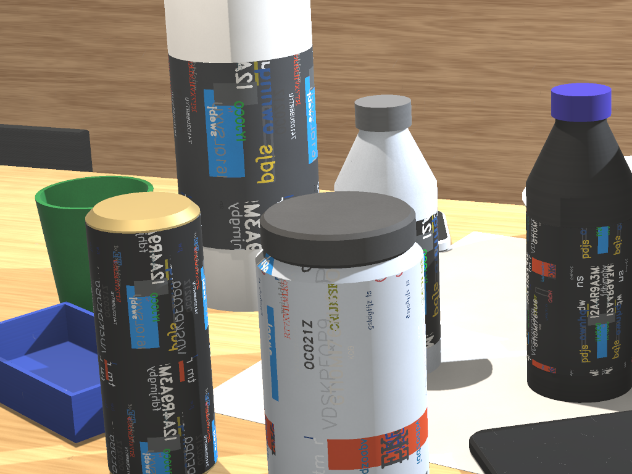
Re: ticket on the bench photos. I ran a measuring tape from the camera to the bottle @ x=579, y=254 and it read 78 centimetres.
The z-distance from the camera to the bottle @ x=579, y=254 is 78 centimetres.
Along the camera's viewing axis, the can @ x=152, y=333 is 71 centimetres out.
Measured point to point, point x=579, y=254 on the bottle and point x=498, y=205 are 35 centimetres apart.
